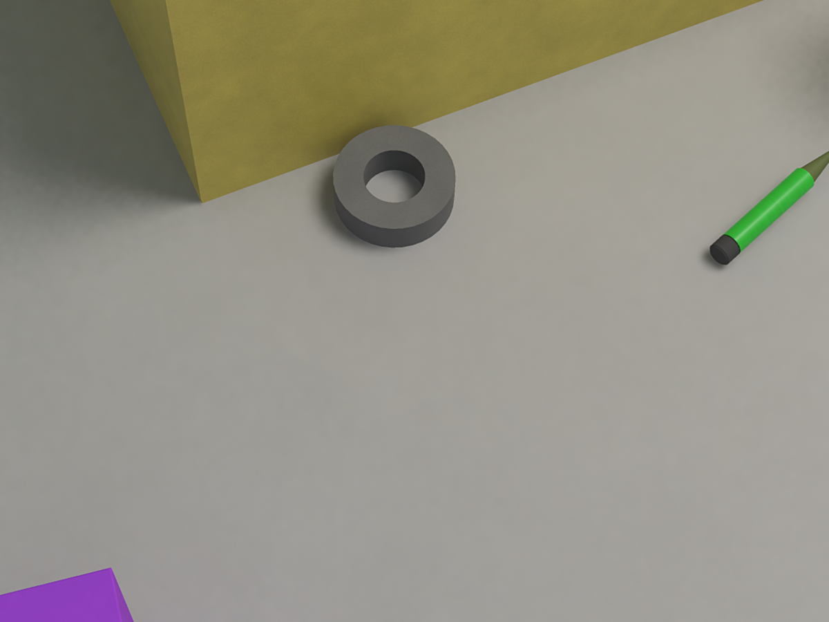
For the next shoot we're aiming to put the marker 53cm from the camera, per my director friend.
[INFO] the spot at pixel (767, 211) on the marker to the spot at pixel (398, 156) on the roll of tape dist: 19.3cm.
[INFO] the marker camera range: 87.9cm.
